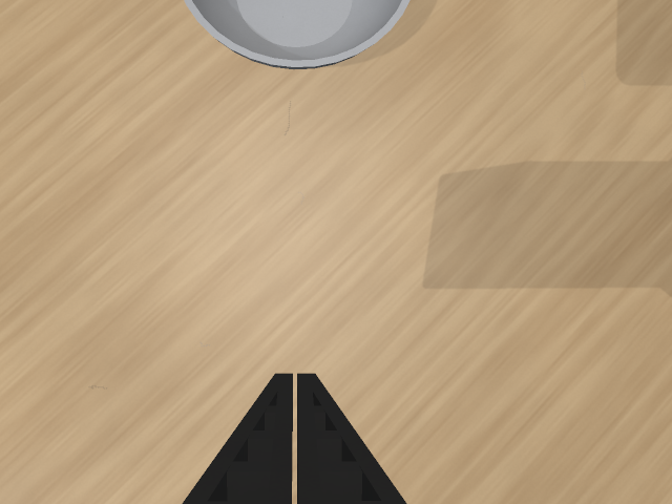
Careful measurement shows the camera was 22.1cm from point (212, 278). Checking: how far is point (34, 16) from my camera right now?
The depth is 23.5cm.
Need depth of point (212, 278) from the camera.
Using the given value, 22.1cm.
